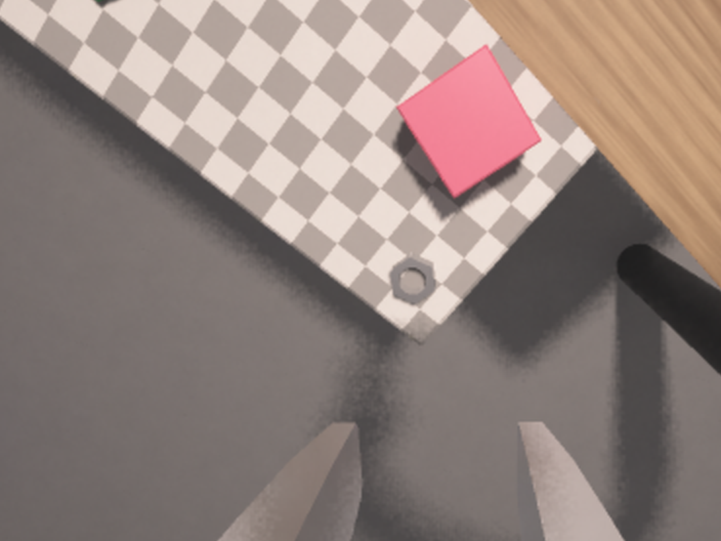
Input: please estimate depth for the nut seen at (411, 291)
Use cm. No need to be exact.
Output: 26
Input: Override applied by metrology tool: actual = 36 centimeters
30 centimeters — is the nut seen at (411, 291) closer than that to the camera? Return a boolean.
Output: False
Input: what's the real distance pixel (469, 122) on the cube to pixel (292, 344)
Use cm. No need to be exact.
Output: 152
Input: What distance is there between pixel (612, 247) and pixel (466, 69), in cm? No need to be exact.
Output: 139
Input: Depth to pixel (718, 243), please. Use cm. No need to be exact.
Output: 32
